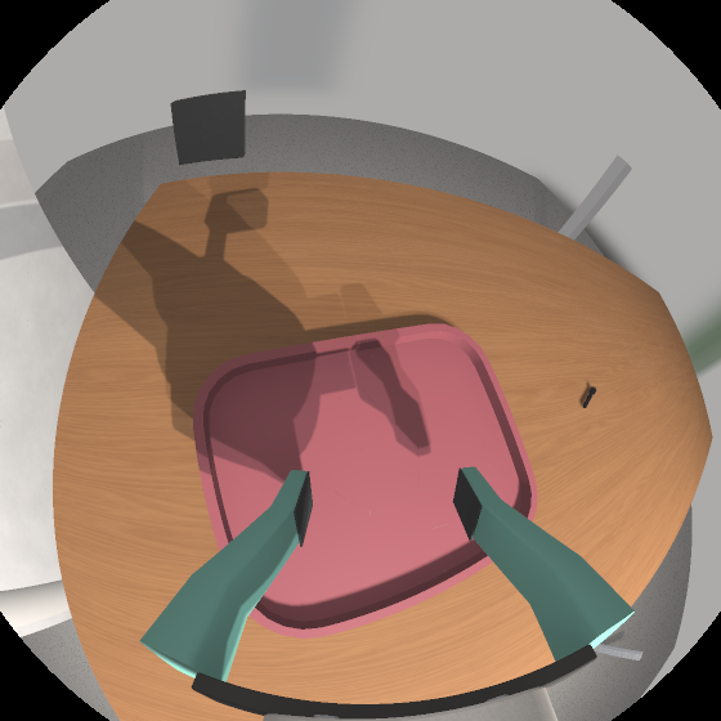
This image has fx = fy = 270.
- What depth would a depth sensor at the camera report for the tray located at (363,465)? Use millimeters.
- 151mm.
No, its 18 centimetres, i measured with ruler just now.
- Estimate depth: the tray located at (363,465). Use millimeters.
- 180mm.
